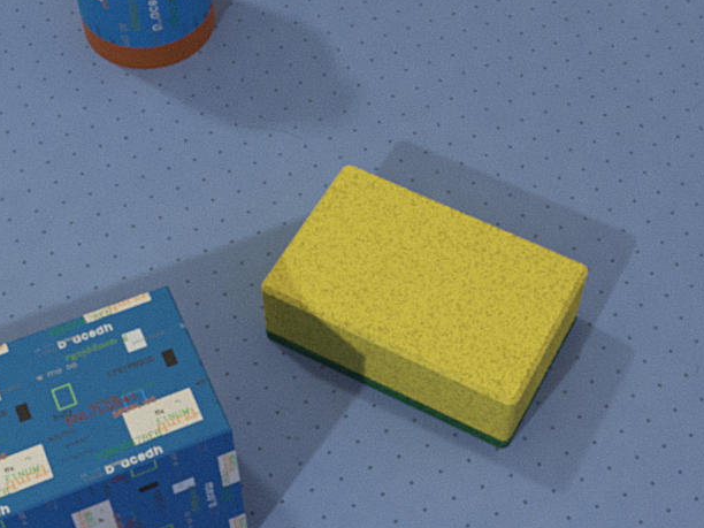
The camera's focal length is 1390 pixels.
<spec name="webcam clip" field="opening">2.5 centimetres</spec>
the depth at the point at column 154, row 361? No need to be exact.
About 47 centimetres.
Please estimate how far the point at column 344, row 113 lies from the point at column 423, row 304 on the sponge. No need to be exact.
Just about 14 centimetres.
